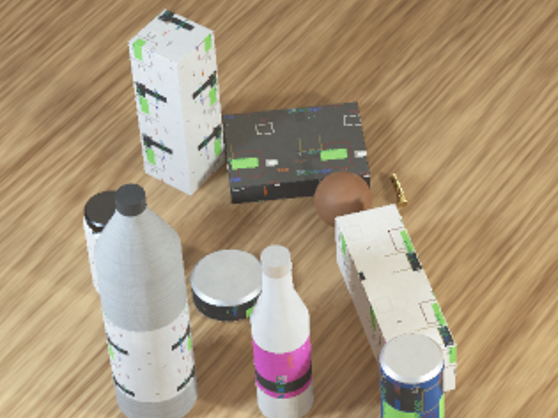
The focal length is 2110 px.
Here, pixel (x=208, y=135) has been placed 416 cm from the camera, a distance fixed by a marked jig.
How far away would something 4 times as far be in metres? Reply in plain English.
That comes to 16.64 meters.
